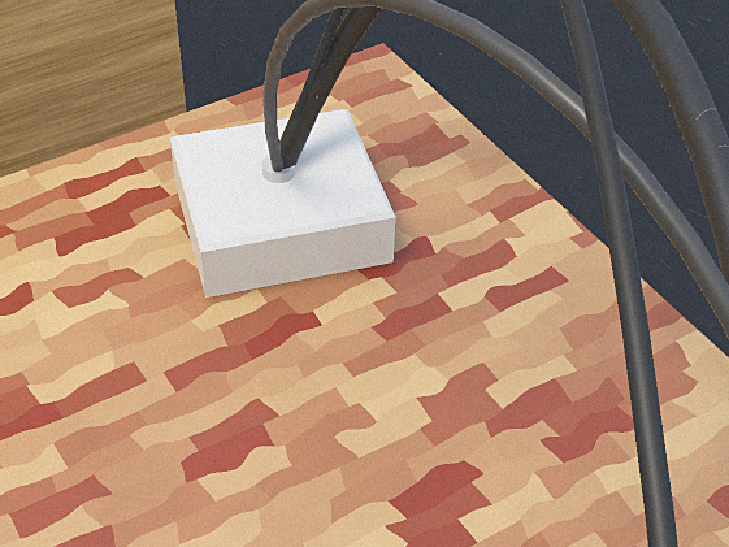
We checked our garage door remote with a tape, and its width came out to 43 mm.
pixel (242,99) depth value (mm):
580
